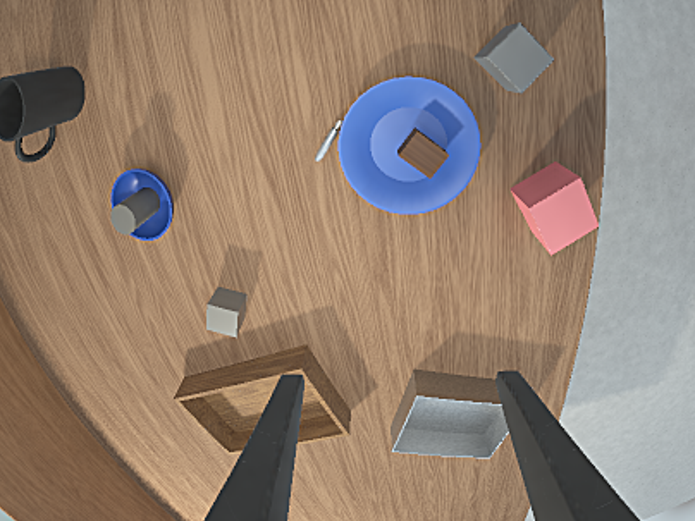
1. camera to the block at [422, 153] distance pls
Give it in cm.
The camera depth at the block at [422, 153] is 36.2 cm.
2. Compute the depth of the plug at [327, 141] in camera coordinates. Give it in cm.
Measured from the camera, the plug at [327, 141] is 38.4 cm away.
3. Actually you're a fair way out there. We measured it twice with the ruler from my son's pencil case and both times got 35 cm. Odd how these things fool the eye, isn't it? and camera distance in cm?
The z-distance from the camera to the plug at [327, 141] is 35 cm.
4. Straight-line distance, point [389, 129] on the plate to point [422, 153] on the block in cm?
Going straight from point [389, 129] on the plate to point [422, 153] on the block covers 4.2 cm.
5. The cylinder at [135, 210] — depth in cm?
The camera is separated from the cylinder at [135, 210] by 34.9 cm.
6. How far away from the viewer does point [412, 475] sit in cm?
The distance from the camera to point [412, 475] is 62 cm.
